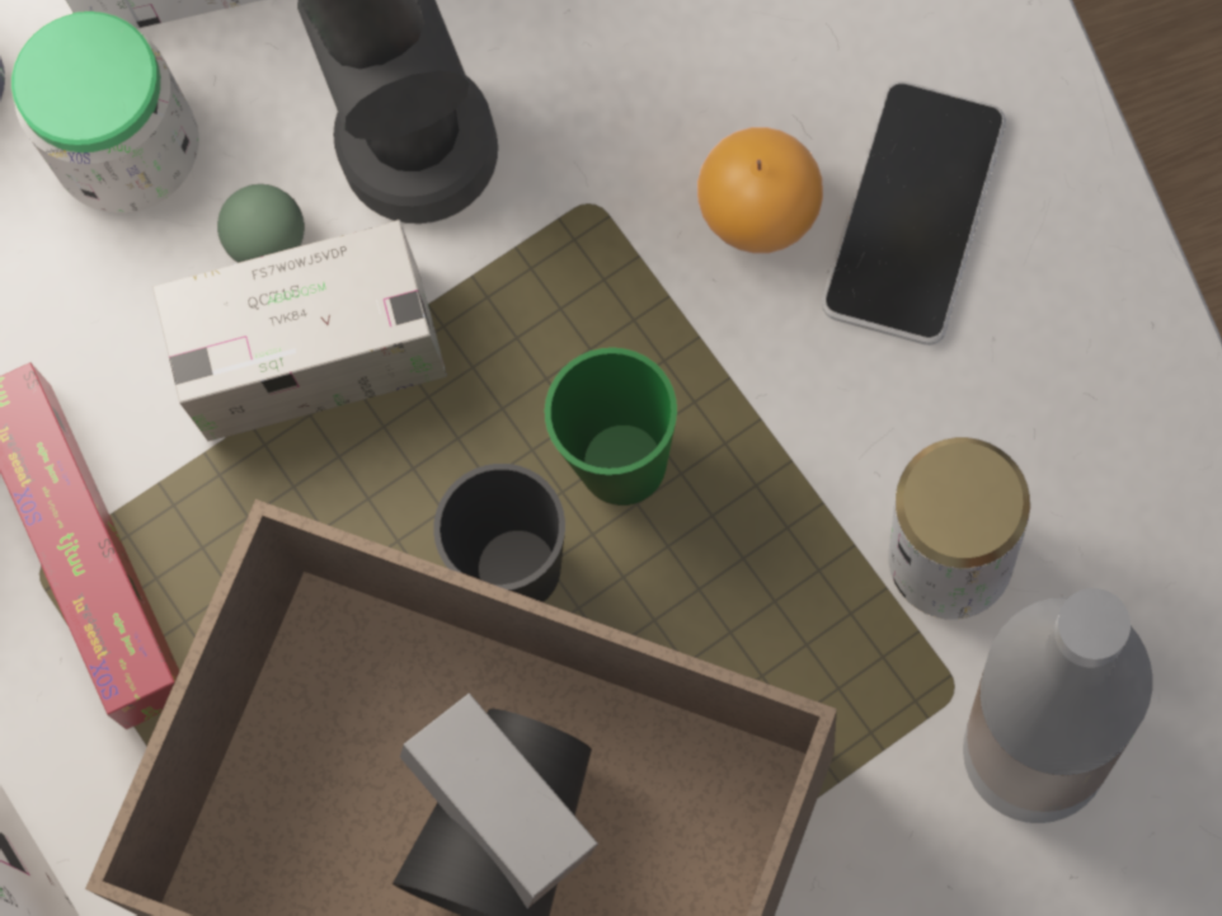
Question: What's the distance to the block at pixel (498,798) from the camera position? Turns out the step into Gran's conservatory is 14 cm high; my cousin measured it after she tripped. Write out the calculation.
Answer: True size ≈ 4.4 cm
Edge pixels: (464, 827), (534, 768)
Apparent size = √((534 - 464)² + (827 - 768)²) = 92 px
Focal length ≈ 2770 px
Distance = focal length × true size / apparent size = 2770 × 4.4 / 92 = 132.5 cm
